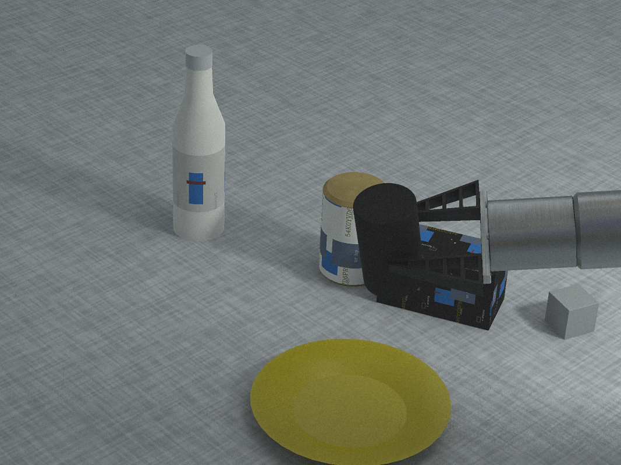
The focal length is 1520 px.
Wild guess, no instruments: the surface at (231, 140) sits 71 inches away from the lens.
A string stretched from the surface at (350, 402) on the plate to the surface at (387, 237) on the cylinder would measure 18 inches.
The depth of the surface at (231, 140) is 78 inches.
